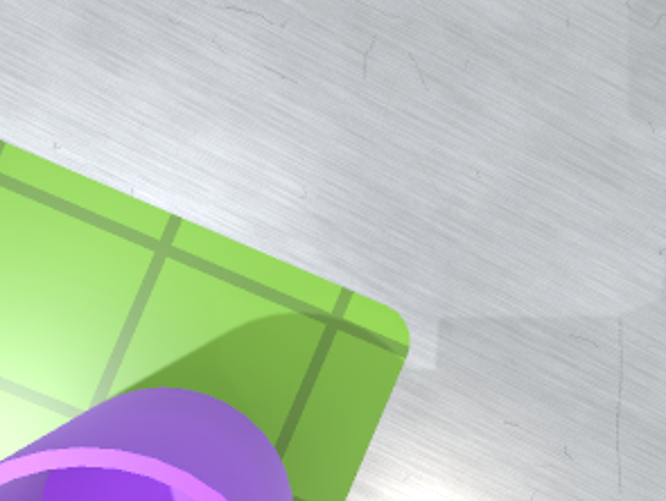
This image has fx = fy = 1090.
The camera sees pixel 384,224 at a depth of 11.3 inches.
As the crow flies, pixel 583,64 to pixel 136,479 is 6.3 inches.
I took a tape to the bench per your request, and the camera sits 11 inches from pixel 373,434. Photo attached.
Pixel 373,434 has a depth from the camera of 11 inches.
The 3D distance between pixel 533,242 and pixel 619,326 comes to 1.3 inches.
